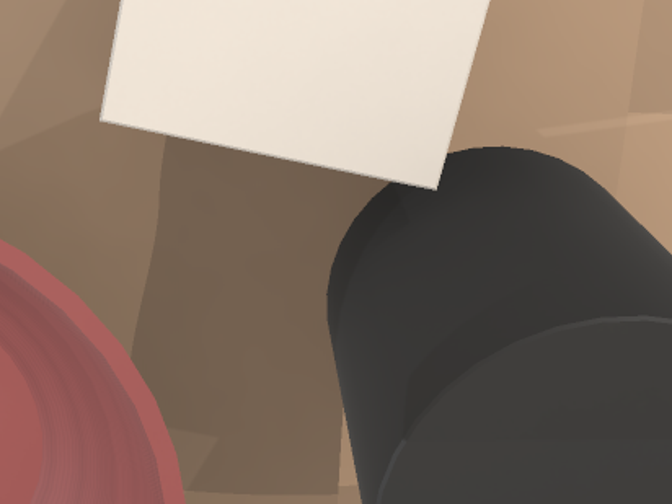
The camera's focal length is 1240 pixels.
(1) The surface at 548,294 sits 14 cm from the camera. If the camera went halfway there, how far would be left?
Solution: 7 cm
